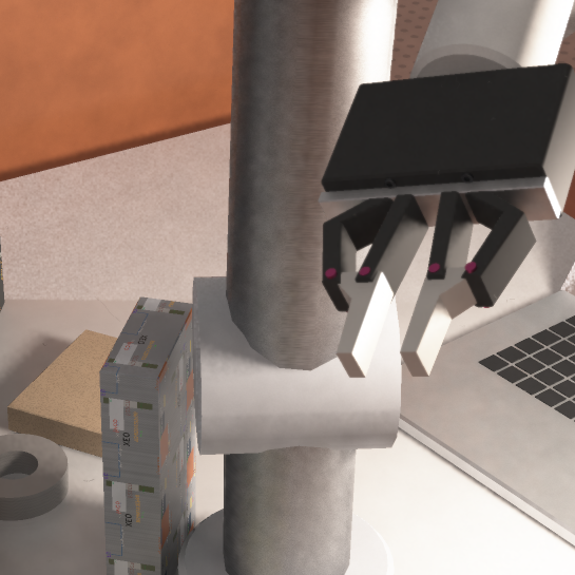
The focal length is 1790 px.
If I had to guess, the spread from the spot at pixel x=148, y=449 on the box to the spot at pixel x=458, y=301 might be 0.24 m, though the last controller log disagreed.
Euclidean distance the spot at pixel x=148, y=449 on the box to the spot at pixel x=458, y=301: 0.402 m
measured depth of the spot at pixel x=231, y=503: 1.056 m
